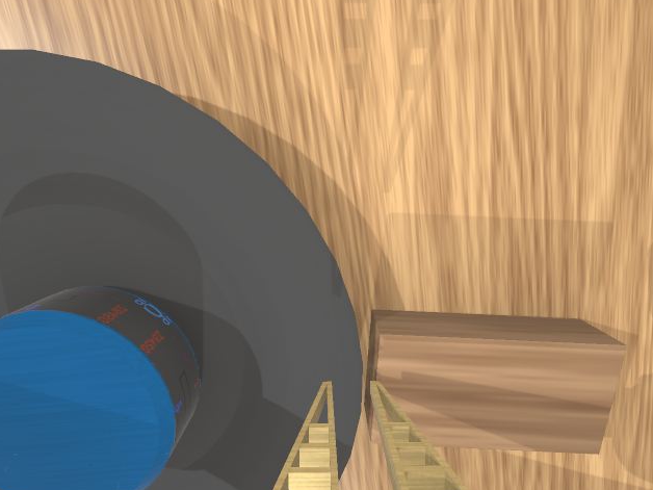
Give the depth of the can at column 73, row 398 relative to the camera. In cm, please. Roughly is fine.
12 cm
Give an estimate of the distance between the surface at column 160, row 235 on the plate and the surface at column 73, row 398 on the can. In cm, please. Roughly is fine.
7 cm
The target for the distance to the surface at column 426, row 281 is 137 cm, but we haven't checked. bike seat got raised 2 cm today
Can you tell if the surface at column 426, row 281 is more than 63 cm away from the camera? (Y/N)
N
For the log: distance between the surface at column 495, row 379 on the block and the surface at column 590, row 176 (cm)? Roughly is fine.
9 cm
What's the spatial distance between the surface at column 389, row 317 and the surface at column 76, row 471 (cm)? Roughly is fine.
13 cm
